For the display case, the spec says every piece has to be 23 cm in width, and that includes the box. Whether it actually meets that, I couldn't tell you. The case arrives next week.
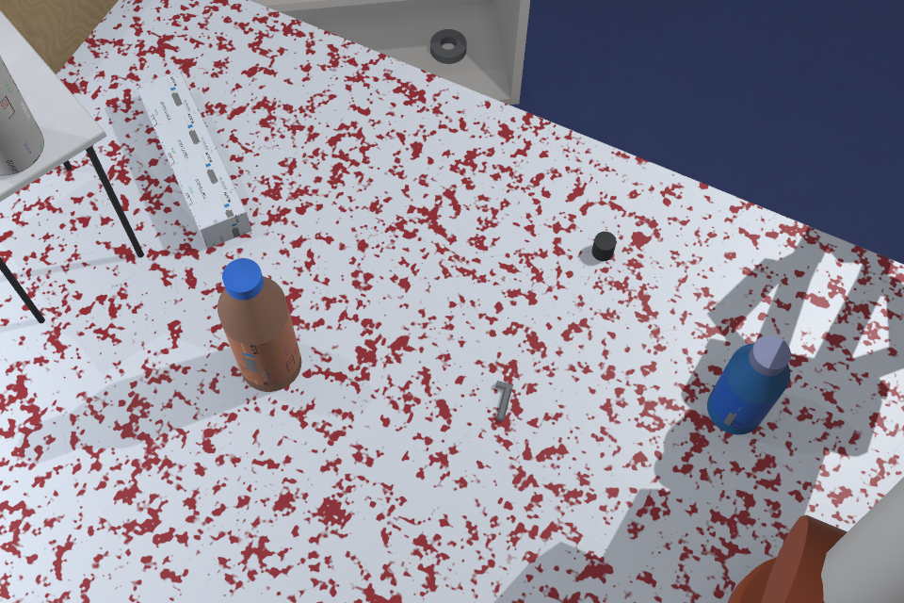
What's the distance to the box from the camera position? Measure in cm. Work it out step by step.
True size ≈ 4.6 cm
Edge pixels: (171, 168), (216, 148)
Apparent size = √((216 − 171)² + (168 − 148)²) = 49 px
Focal length ≈ 1090 px
Depth = focal length × true size / apparent size = 1090 × 4.6 / 49 = 102.3 cm
